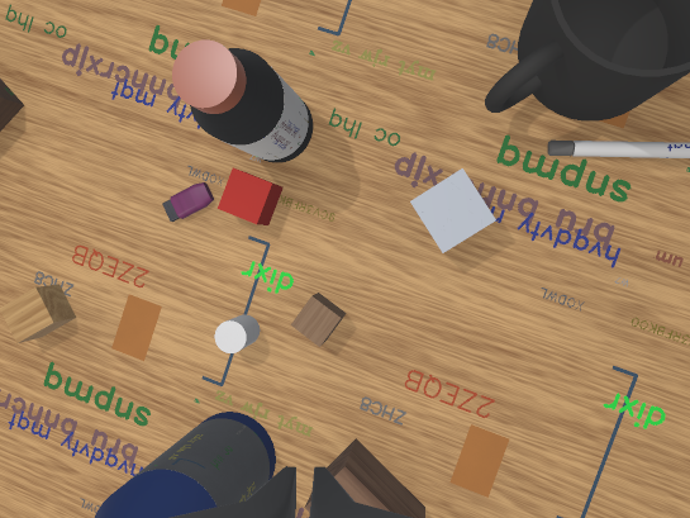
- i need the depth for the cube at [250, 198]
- 0.36m
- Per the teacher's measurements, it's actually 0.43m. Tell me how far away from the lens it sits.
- 0.43m
